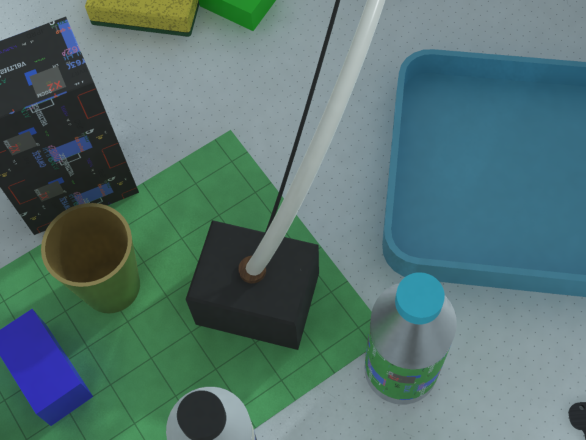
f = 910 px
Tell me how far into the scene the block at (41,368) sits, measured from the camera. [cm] about 68.4 centimetres
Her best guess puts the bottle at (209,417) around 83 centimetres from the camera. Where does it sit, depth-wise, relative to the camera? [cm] about 56.9 centimetres
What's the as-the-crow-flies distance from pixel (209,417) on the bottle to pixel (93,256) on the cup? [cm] about 22.8 centimetres
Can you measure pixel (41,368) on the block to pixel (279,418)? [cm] about 18.4 centimetres
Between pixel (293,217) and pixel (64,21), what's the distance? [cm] about 21.9 centimetres
